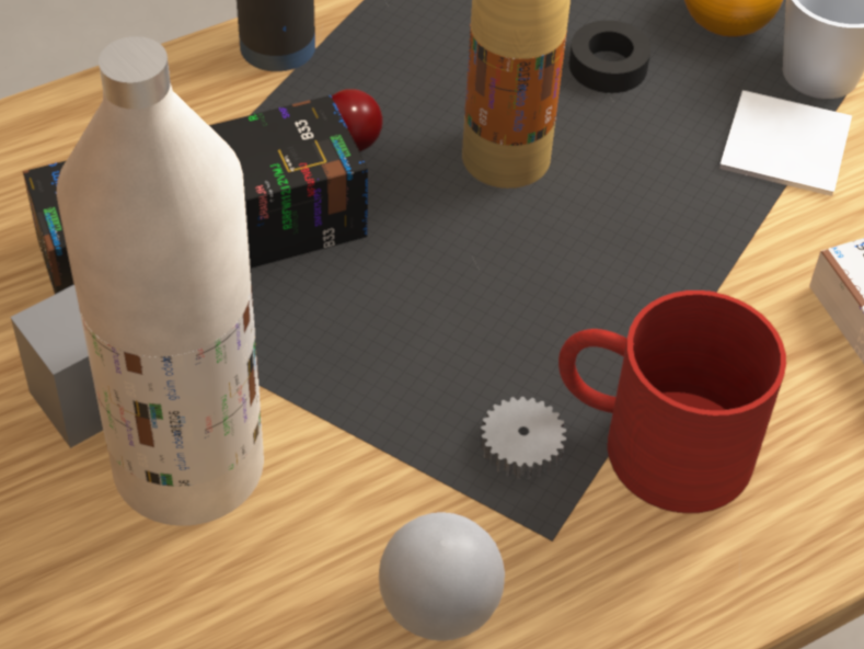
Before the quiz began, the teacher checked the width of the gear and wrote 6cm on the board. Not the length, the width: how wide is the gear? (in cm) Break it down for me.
Real size = 6.0 cm (from the question)
There's nothing to calculate: the width is 6.0 cm.
